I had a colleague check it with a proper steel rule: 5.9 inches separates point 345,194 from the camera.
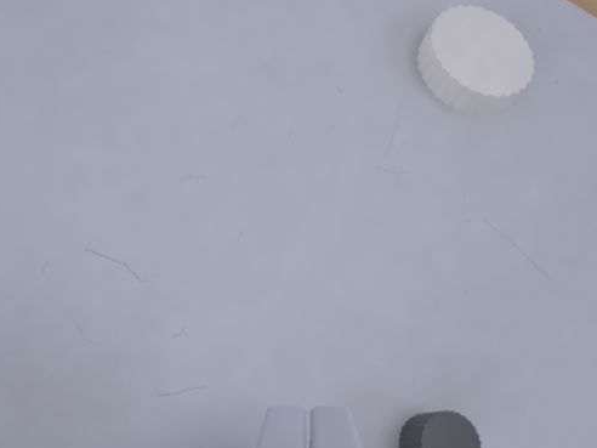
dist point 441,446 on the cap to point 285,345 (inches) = 1.6
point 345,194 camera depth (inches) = 5.9
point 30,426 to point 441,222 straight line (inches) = 4.5
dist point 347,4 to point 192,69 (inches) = 2.4
